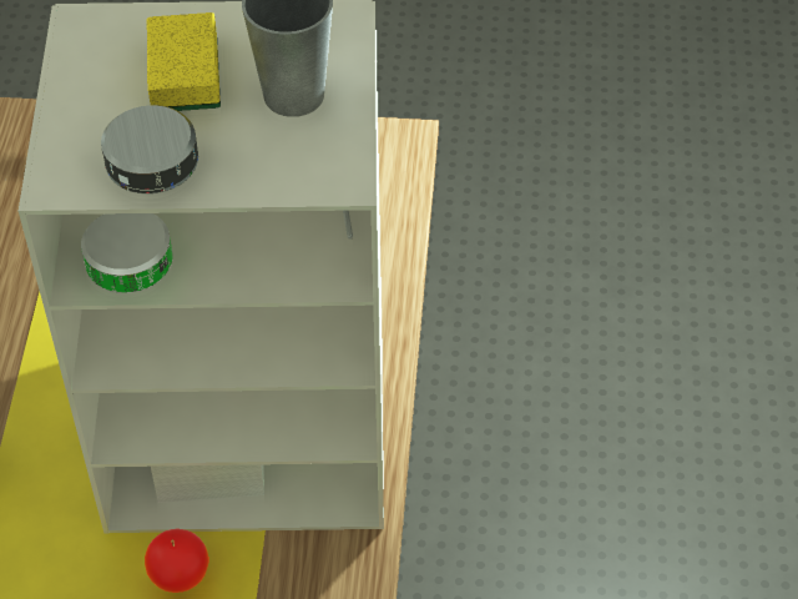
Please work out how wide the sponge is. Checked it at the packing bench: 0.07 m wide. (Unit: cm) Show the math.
Real size ~ 7.0 cm (given)
Answer: 7.0 cm
